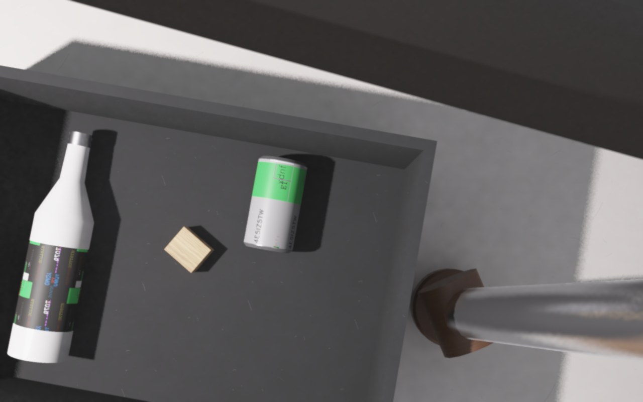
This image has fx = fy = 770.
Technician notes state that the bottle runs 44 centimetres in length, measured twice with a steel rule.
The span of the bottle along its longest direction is 44 centimetres.
